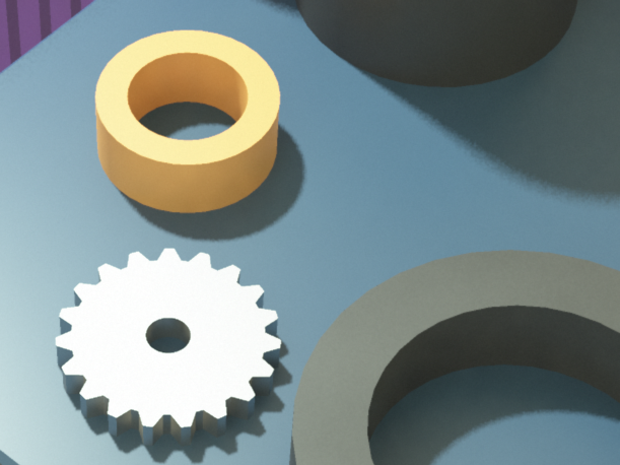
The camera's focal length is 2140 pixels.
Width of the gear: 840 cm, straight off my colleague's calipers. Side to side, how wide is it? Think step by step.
840 cm can't be right, so I'll go by the picture.
Distance from the camera ≈ 53.0 cm
Opposite edges: (56, 344), (279, 350)
Size in pixels = √((279 − 56)² + (350 − 344)²) = 223 px
Real size = distance from the camera × size in pixels ÷ focal length = 53.0 × 223 ÷ 2140 = 5.5 cm
